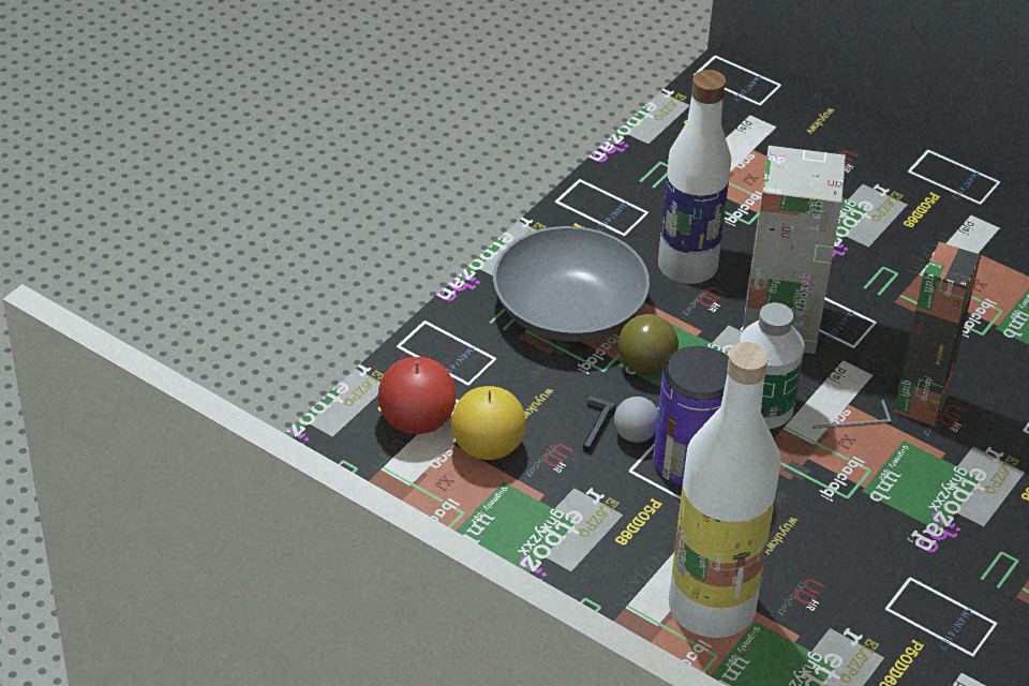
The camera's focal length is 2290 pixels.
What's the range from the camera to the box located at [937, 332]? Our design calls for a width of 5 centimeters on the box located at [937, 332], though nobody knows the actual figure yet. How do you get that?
Real size ~ 4.4 cm
Edges: (912, 328), (960, 339)
Apparent size = sqrt((960 - 912)**2 + (339 - 328)**2) = 49 px
Distance = focal length * real size / apparent size = 2290 * 4.4 / 49 = 205.6 cm
